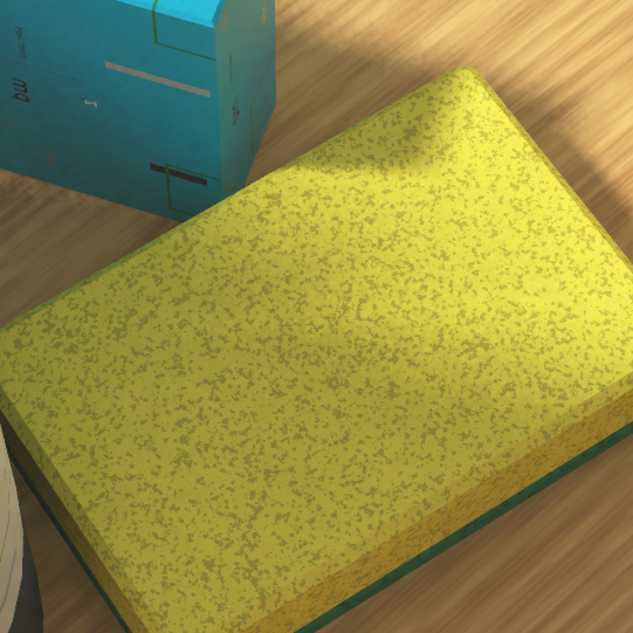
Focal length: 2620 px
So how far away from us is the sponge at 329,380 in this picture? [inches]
17.7 inches
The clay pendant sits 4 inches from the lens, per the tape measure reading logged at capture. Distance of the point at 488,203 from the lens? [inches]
18.3 inches
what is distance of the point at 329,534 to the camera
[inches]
17.2 inches
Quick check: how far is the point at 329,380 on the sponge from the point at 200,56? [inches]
2.4 inches
